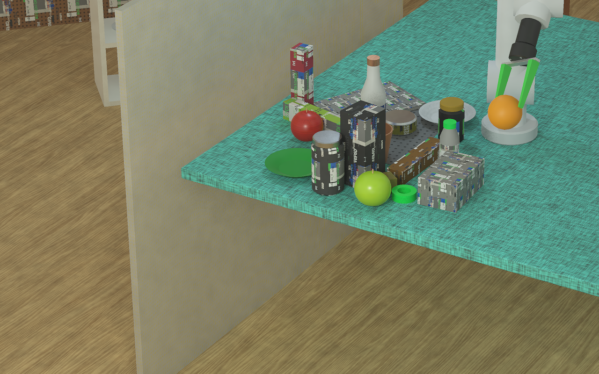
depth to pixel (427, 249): 5.81 m
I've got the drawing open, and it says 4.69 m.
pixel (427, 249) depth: 4.69 m
